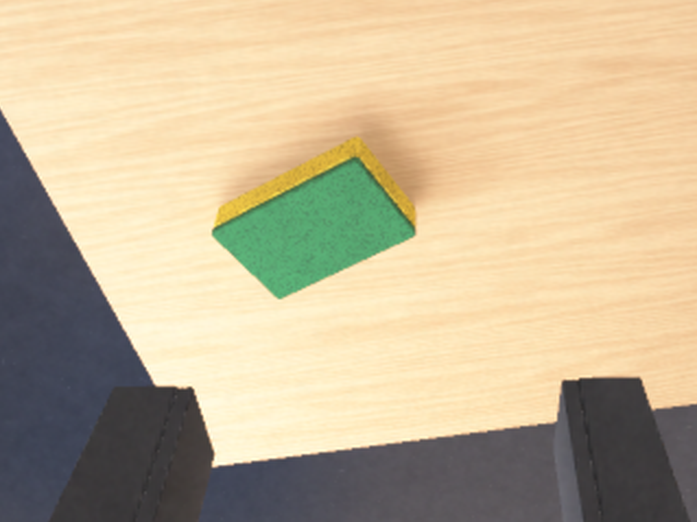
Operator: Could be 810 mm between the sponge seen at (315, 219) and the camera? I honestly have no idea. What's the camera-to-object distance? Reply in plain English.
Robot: The depth at the sponge seen at (315, 219) is 484 mm.
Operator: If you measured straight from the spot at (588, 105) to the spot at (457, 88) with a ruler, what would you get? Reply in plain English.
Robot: Straight-line distance, the spot at (588, 105) to the spot at (457, 88): 81 mm.
